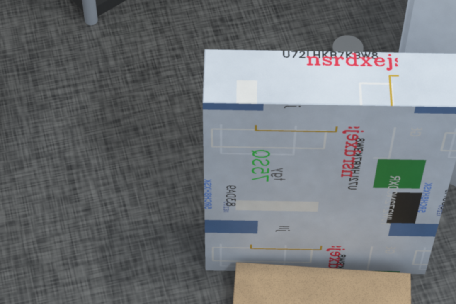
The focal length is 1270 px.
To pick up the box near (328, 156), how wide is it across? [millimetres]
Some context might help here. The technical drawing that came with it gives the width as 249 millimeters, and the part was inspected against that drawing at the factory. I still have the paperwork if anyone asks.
249
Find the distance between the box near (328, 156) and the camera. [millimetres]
1256
